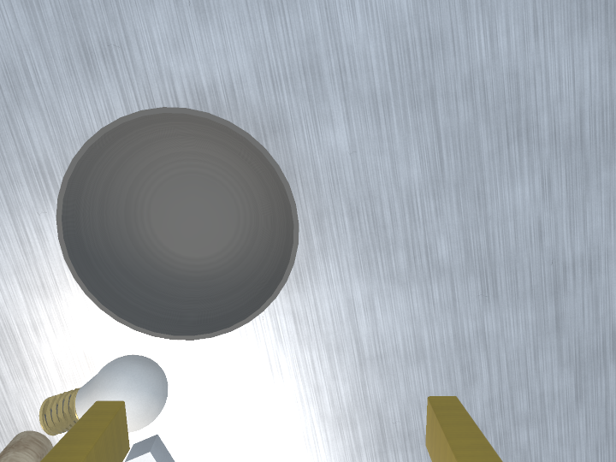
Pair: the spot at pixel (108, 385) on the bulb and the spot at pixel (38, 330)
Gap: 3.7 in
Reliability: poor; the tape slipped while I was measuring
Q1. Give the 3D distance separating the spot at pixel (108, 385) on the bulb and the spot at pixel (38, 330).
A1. 3 in

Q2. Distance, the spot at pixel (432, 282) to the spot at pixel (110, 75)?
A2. 9.8 in

